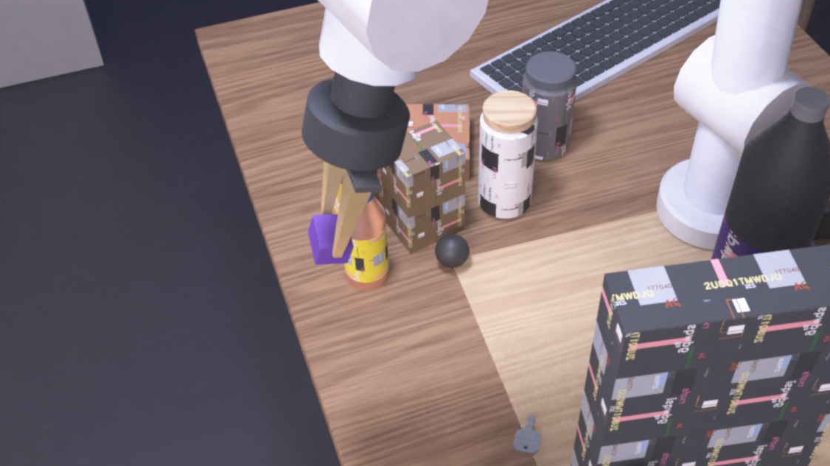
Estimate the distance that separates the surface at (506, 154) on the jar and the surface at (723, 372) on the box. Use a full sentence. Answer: The direct distance between the surface at (506, 154) on the jar and the surface at (723, 372) on the box works out to 427 mm.
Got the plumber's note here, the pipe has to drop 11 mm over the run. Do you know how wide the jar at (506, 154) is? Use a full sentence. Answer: The width of the jar at (506, 154) is 63 mm.
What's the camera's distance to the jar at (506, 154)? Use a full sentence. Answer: Seen from the camera, the jar at (506, 154) lies at a depth of 1137 mm.
